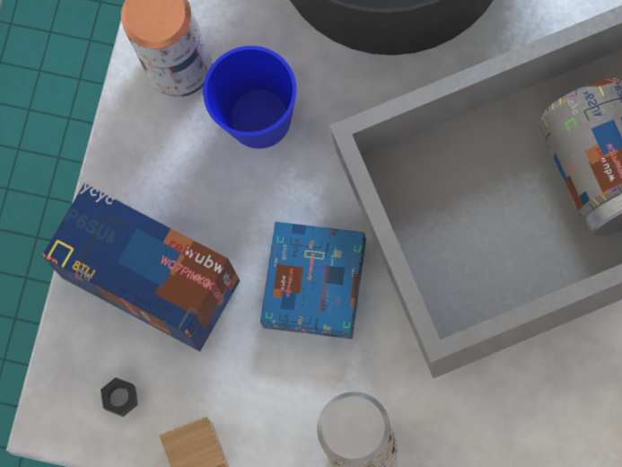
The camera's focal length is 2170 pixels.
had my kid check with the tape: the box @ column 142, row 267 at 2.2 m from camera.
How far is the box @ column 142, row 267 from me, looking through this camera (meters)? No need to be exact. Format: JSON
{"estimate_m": 2.2}
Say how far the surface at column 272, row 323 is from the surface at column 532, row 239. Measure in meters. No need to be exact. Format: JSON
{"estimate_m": 0.3}
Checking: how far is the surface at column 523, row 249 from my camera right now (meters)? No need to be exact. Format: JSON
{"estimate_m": 2.3}
